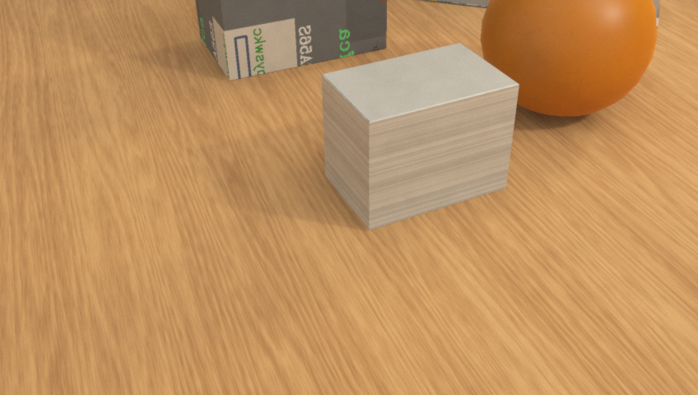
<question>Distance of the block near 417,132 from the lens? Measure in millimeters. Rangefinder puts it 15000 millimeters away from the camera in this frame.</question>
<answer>Roughly 301 millimeters. The 15000 millimeters figure must have the wrong number or unit.</answer>
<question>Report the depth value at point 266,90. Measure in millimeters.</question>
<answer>Roughly 419 millimeters.</answer>
